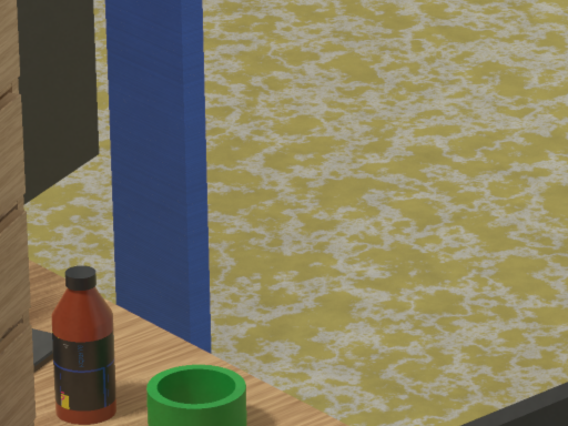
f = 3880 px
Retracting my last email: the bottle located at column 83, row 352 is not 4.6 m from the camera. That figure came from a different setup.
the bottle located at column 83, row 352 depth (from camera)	3.73 m
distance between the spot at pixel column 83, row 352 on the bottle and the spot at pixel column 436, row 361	2.17 m
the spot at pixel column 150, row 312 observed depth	5.43 m
